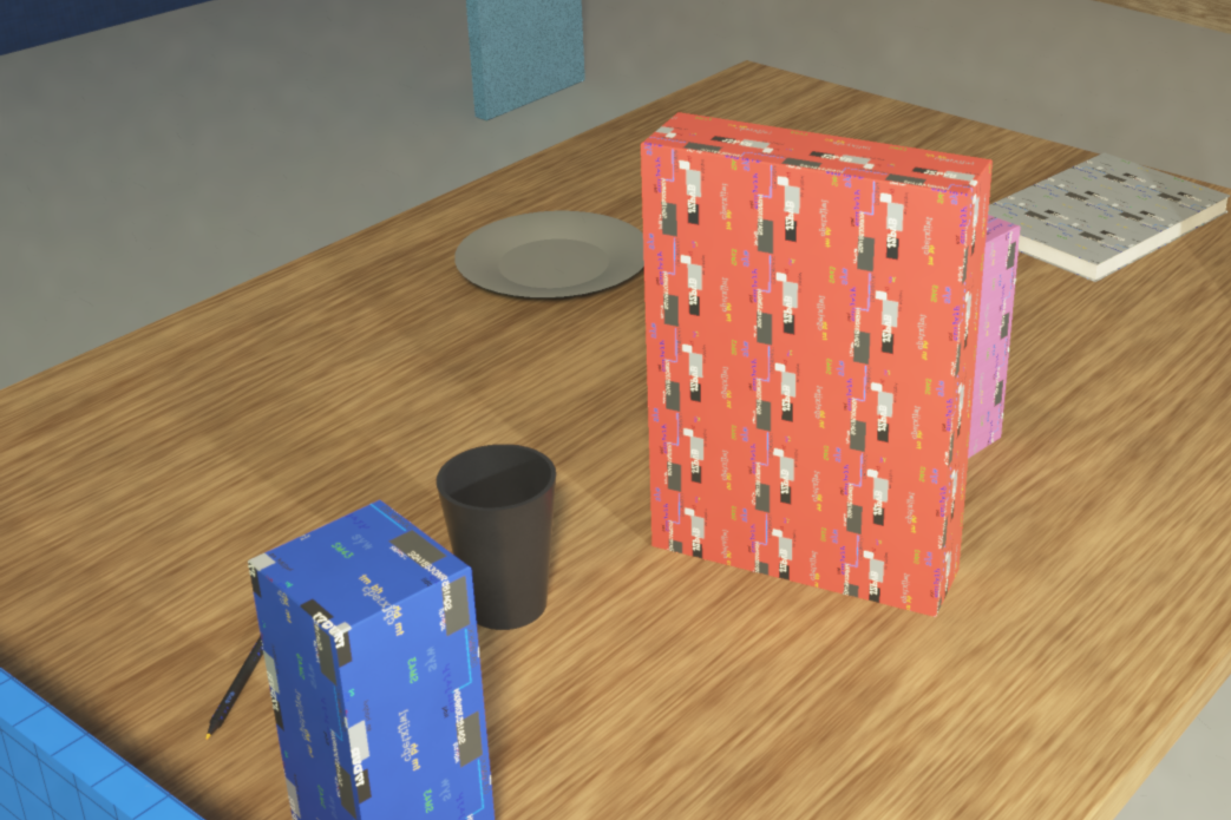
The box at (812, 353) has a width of 0.2 m.
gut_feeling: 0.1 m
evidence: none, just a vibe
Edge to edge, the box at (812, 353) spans 0.2 m.
